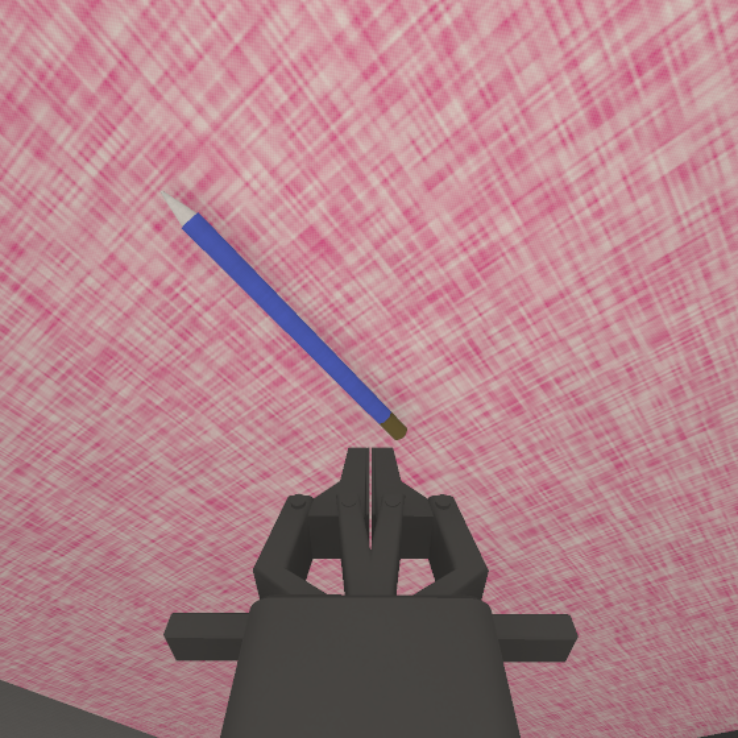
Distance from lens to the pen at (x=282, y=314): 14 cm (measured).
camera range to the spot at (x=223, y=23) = 10.4 cm
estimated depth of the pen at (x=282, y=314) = 14 cm
